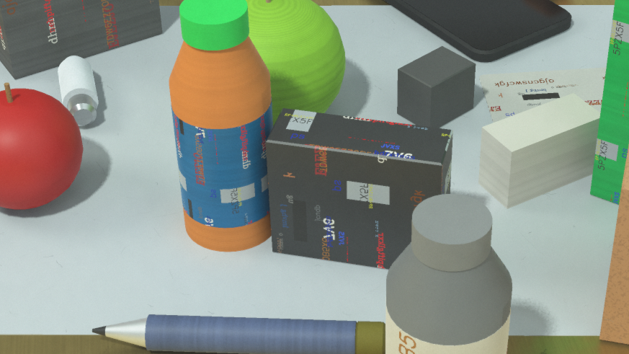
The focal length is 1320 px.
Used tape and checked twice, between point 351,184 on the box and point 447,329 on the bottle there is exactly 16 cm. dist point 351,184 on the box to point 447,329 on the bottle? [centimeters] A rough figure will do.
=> 16 cm
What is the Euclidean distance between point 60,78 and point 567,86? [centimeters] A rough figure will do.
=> approximately 37 cm
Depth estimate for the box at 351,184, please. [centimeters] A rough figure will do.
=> approximately 77 cm
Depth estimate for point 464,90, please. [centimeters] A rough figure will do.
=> approximately 92 cm
